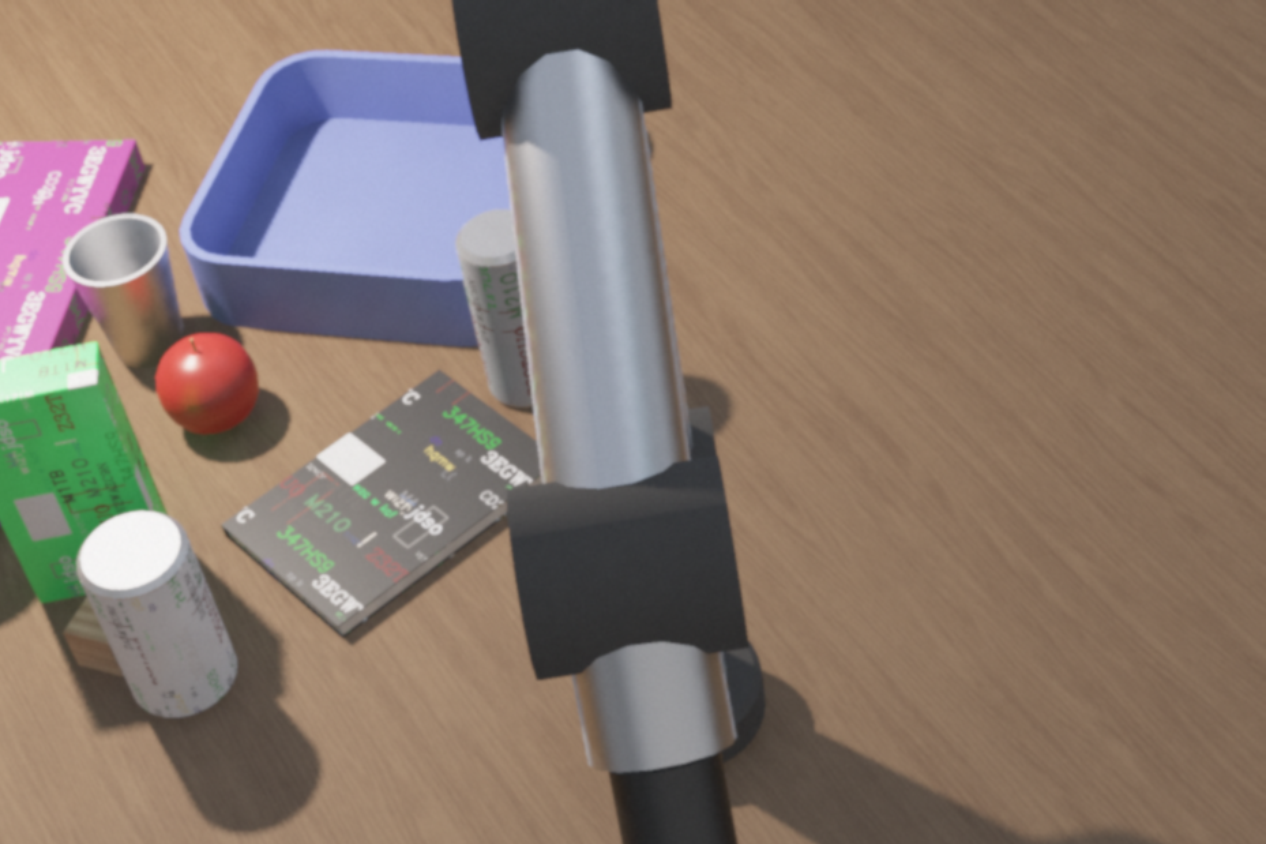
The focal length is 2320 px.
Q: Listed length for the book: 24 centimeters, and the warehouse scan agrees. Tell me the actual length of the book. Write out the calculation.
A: Physical size = 24.0 cm (from the question)
No estimate is needed, so the answer is 24.0 cm.
